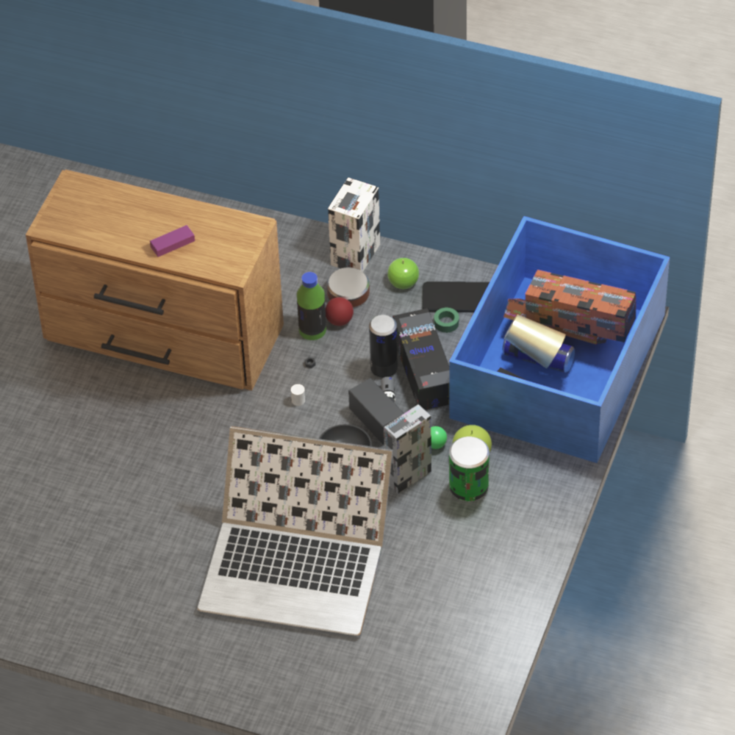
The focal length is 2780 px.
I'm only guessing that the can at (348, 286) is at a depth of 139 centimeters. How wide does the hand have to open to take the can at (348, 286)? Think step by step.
Distance ~ 552.5 cm
Edges: (328, 279), (369, 292)
Apparent size = sqrt((369 - 328)**2 + (292 - 279)**2) = 43 px
Actual size = distance * apparent size / focal length = 552.5 * 43 / 2780 = 8.5 cm
